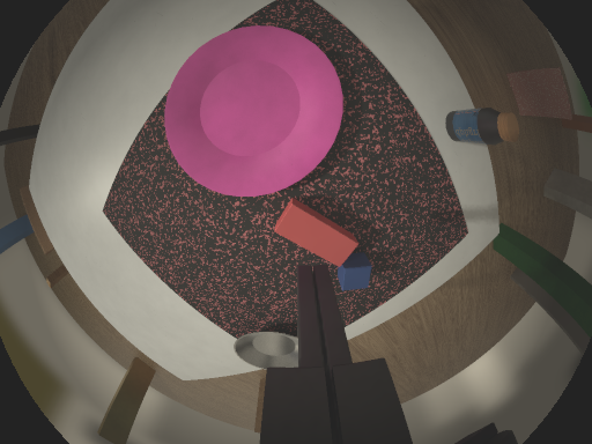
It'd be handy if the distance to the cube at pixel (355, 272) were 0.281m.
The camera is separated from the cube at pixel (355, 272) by 0.212m.
